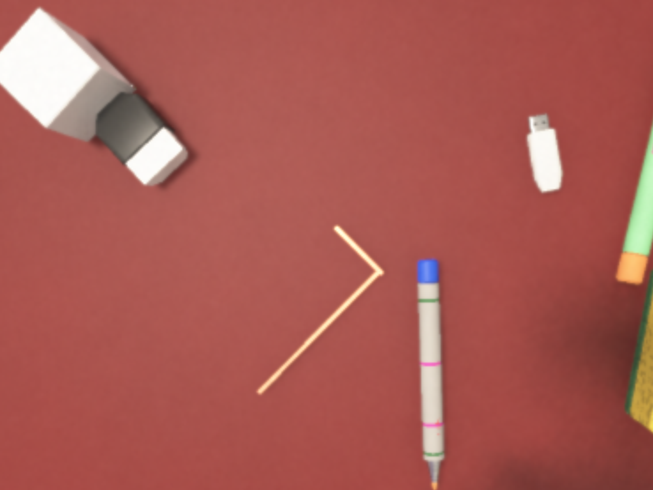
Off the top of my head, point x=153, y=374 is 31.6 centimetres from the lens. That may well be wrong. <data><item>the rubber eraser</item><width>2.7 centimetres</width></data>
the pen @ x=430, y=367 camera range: 24.9 centimetres.
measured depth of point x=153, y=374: 27.5 centimetres.
